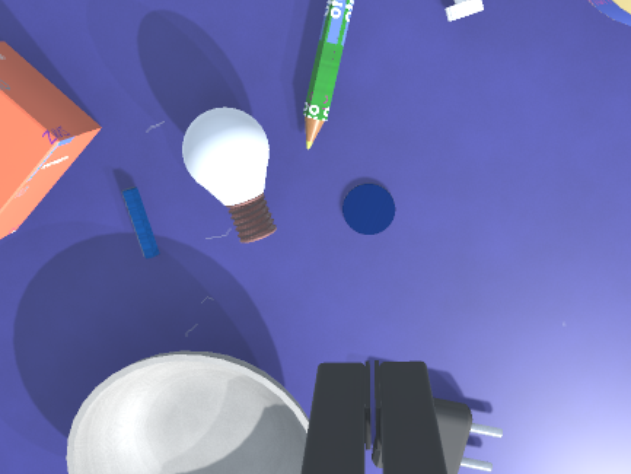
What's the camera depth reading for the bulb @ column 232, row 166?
It's about 268 millimetres away.

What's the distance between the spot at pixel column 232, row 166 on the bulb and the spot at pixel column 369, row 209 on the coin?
The distance is about 65 millimetres.

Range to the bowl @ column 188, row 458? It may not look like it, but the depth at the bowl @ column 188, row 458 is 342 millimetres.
It's 342 millimetres away.

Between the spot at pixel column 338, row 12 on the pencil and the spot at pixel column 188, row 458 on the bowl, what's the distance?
It comes to 221 millimetres.

